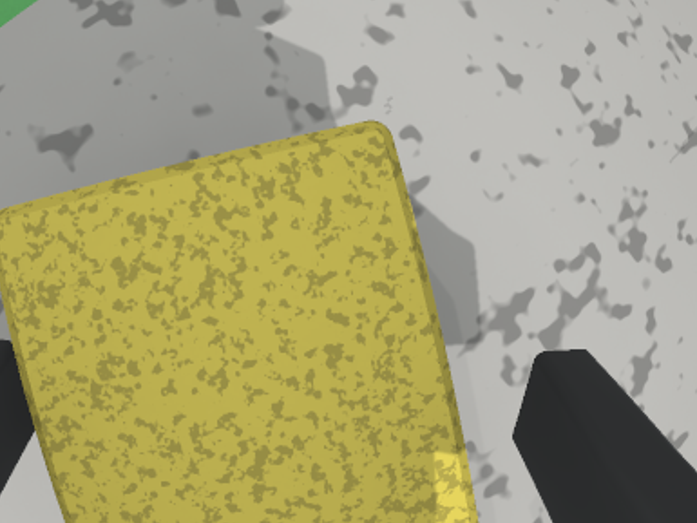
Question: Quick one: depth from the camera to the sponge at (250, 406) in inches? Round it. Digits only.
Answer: 3

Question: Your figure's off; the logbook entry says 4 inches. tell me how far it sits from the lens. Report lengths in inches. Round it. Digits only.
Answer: 4

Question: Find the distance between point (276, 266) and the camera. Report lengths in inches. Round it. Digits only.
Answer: 4

